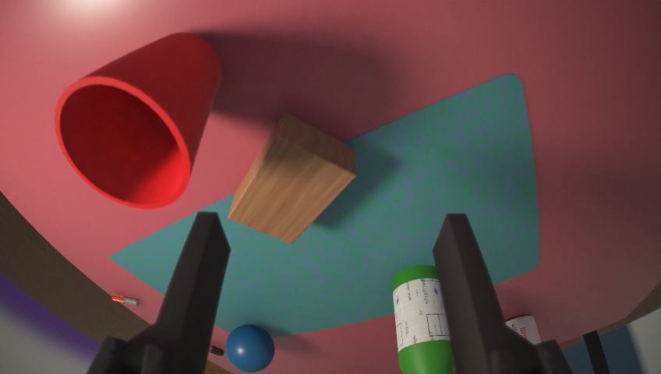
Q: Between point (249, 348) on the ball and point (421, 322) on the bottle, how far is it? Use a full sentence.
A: From point (421, 322) on the bottle to point (249, 348) on the ball it is 221 millimeters.
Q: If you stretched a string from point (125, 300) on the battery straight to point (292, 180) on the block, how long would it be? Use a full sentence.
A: The segment joining point (125, 300) on the battery and point (292, 180) on the block has a length of 364 millimeters.
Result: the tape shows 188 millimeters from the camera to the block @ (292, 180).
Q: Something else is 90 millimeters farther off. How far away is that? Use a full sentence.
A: Going by the figure you gave, it's 278 millimeters.
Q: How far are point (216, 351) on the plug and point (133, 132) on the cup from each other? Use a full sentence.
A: The straight-line distance between point (216, 351) on the plug and point (133, 132) on the cup is 469 millimeters.
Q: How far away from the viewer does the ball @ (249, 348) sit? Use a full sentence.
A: Relative to the camera, the ball @ (249, 348) sits at a depth of 358 millimeters.
